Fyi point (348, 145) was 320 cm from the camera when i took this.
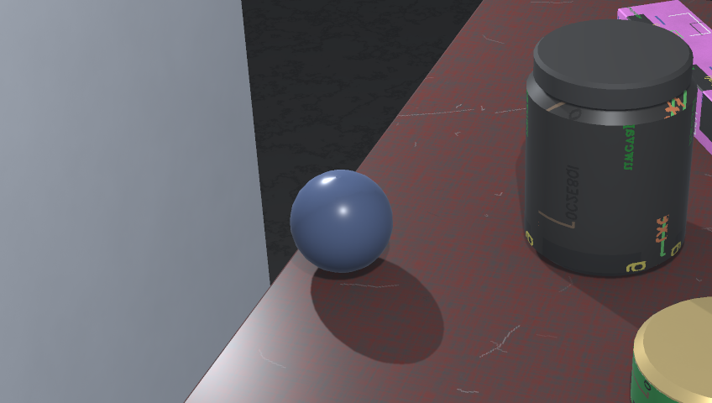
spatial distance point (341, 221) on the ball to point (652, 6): 43.6 cm
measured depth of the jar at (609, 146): 88.7 cm
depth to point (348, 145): 320 cm
